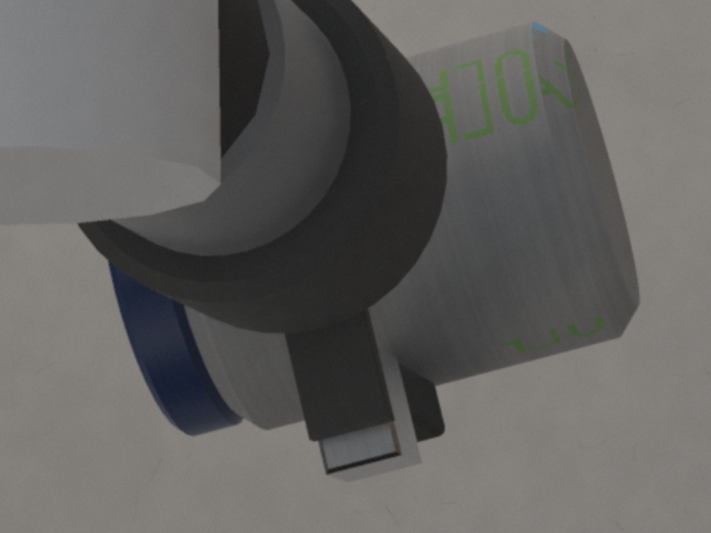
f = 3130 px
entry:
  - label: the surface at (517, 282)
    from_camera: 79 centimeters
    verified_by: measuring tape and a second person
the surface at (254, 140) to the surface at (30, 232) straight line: 129.3 centimeters.
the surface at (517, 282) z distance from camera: 79 centimeters.
